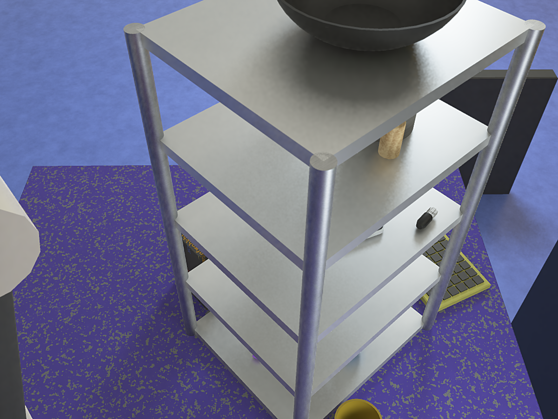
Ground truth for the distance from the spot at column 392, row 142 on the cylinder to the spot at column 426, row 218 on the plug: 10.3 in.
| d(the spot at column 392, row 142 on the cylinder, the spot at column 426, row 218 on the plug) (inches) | 10.3 |
